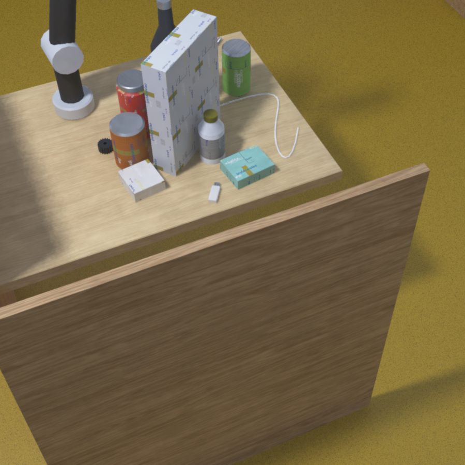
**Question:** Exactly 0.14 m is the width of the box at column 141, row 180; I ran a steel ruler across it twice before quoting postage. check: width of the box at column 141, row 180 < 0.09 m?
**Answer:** No.

